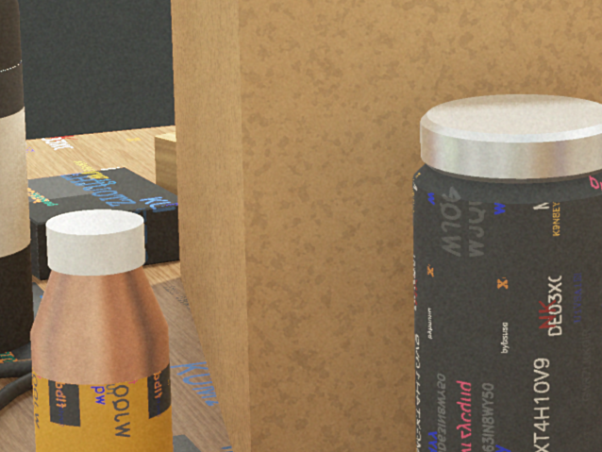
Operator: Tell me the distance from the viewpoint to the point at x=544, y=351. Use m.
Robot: 0.795
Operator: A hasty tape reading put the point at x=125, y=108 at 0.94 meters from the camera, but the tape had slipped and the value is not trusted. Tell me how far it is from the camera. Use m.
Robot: 4.929
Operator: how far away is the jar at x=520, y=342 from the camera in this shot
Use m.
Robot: 0.794
